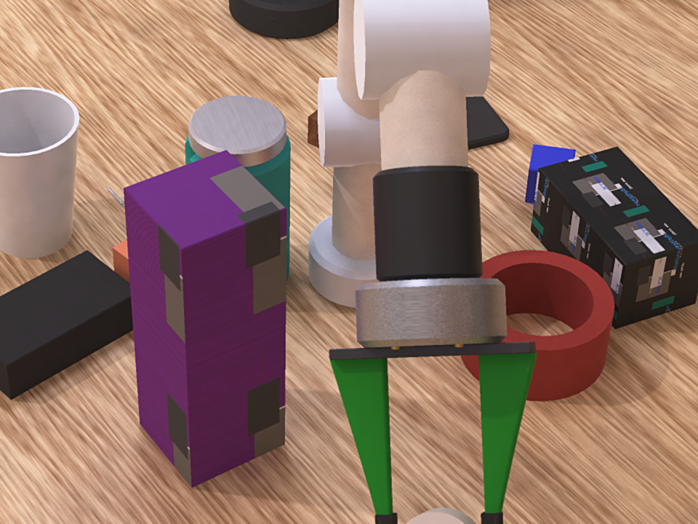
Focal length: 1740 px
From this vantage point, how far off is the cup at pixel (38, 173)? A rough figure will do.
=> around 123 centimetres
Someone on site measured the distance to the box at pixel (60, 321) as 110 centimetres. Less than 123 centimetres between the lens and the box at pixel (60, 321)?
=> yes
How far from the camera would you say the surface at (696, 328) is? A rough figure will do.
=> around 116 centimetres
